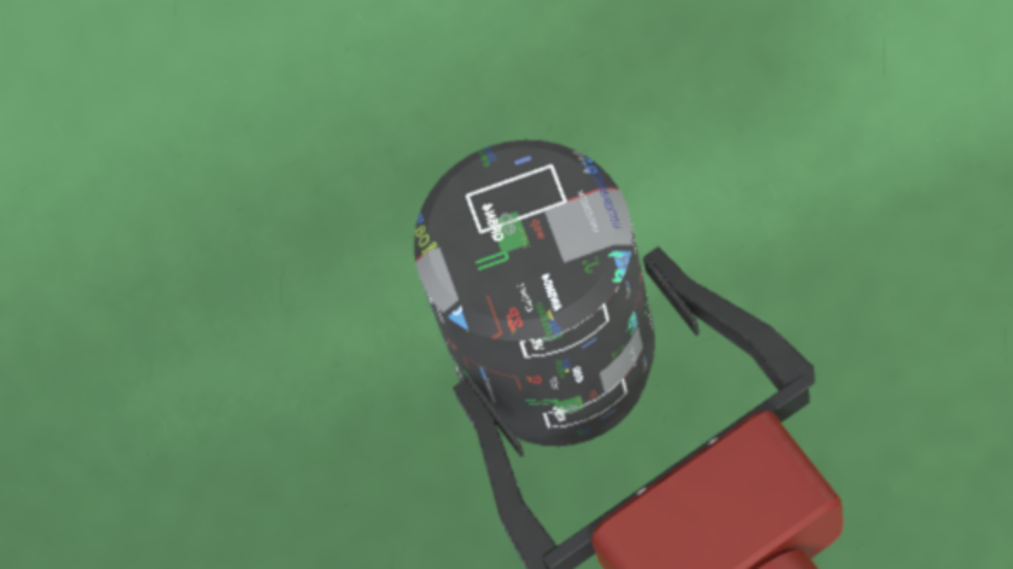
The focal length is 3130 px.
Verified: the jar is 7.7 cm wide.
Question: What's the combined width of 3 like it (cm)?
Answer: 23.1

